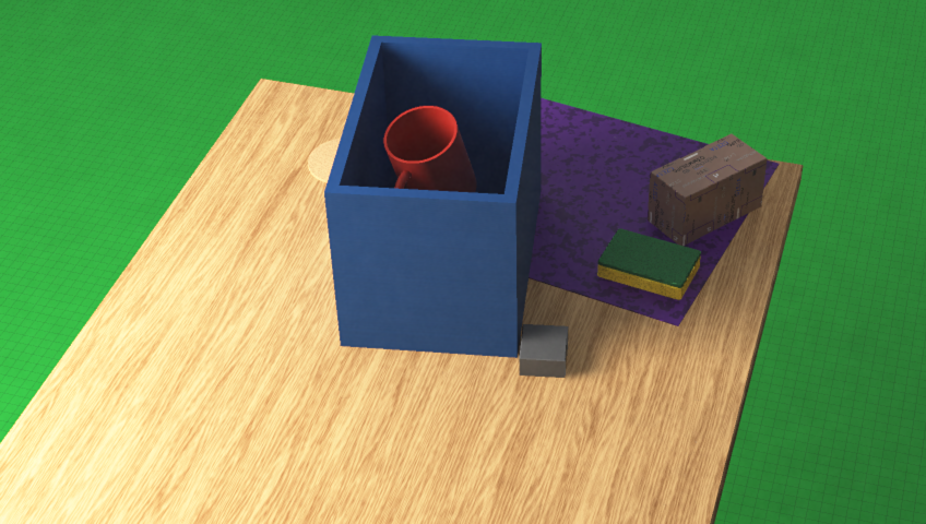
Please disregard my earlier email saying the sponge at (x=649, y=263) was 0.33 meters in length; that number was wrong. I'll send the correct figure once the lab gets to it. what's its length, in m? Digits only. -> 0.11
